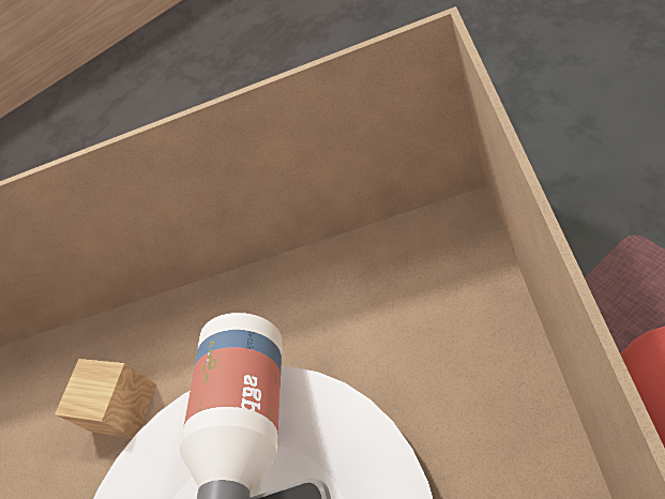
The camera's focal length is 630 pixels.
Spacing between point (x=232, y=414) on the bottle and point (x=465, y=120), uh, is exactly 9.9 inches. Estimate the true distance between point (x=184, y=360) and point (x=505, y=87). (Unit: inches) 14.2 inches
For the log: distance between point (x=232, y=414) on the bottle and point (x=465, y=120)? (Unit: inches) 9.9 inches
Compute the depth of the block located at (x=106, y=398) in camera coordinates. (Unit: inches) 17.9 inches
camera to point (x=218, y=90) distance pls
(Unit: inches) 27 inches
